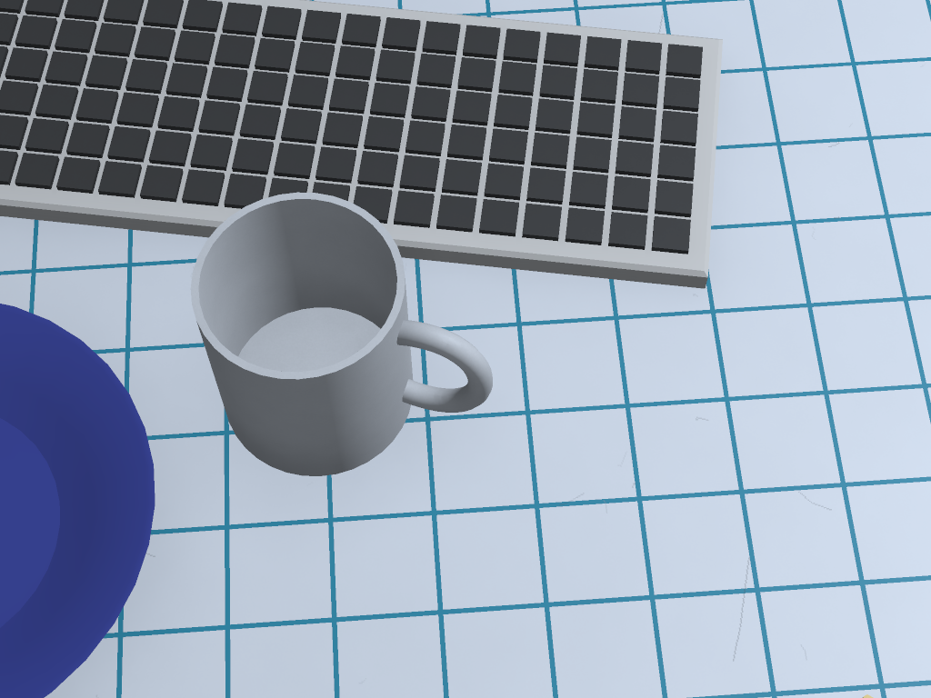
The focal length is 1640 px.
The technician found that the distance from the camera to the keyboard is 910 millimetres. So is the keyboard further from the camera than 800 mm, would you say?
Yes.
